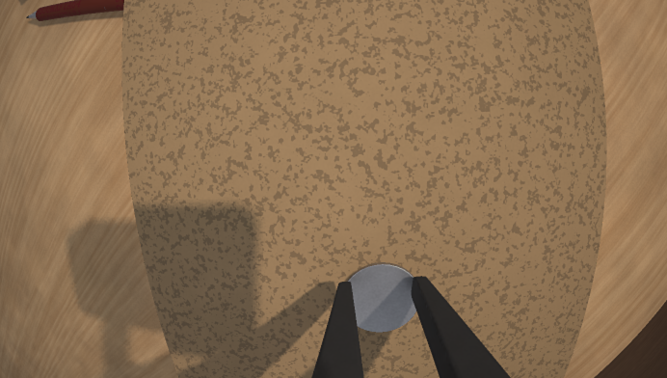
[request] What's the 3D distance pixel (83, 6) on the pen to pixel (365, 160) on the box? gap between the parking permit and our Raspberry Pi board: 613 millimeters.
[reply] about 175 millimeters
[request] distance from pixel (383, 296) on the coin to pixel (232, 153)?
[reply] about 64 millimeters
